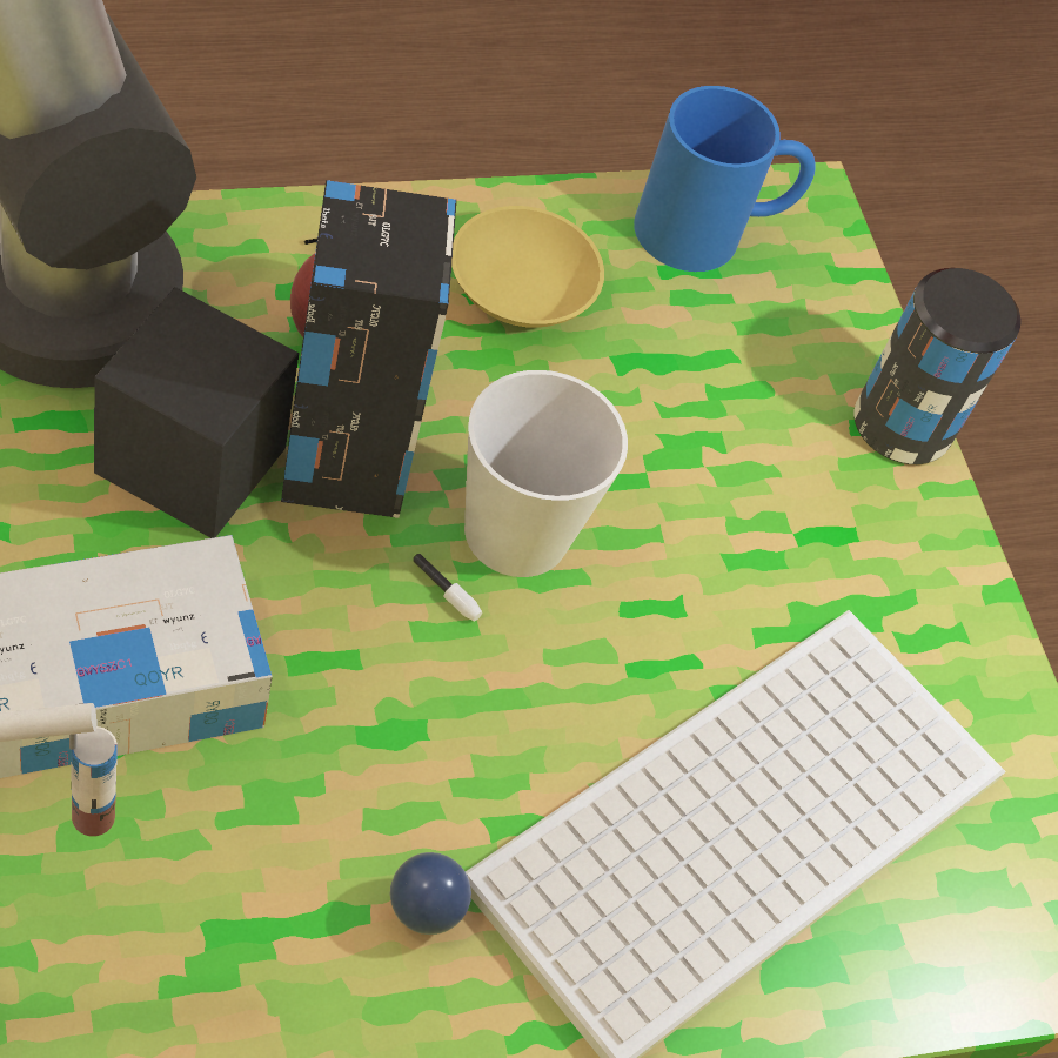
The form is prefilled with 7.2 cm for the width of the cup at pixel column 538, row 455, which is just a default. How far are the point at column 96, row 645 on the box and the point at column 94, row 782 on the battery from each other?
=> The 3D distance between the point at column 96, row 645 on the box and the point at column 94, row 782 on the battery comes to 25.5 cm.
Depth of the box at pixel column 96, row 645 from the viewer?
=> The camera is separated from the box at pixel column 96, row 645 by 105.1 cm.
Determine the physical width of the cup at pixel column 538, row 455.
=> In reality, the cup at pixel column 538, row 455 is 8.8 cm wide.
